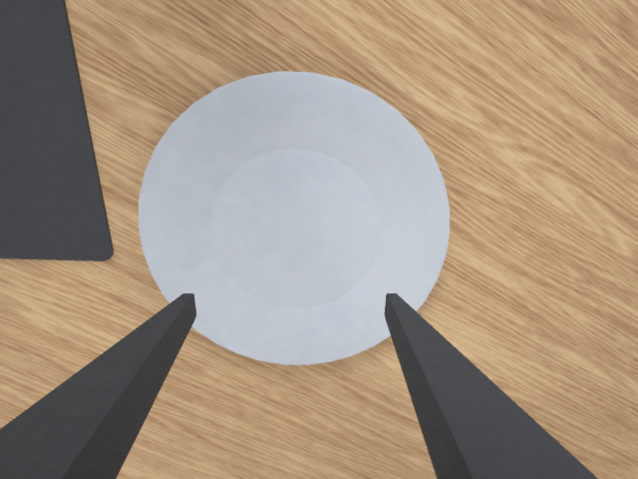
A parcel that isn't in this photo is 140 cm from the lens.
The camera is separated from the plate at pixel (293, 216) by 27 cm.
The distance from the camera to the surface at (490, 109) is 24 cm.
